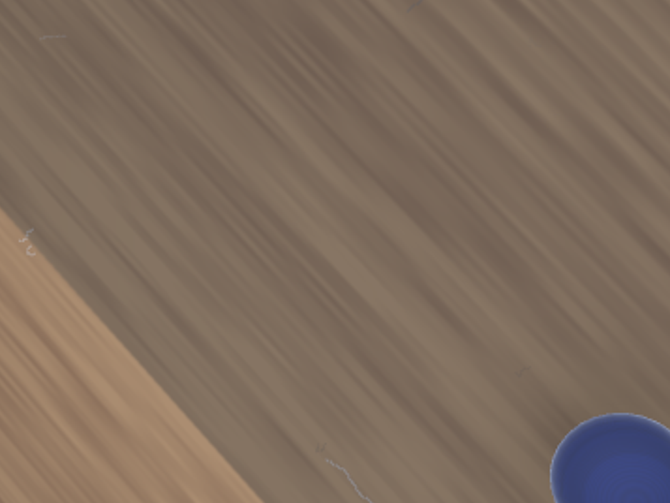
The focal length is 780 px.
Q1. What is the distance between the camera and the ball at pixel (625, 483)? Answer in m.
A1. 0.22 meters

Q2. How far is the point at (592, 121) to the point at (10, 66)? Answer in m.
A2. 0.209 meters

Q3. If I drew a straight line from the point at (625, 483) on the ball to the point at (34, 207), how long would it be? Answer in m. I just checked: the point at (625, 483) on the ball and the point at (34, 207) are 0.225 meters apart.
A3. 0.225 meters

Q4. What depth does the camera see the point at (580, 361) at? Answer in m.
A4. 0.261 meters

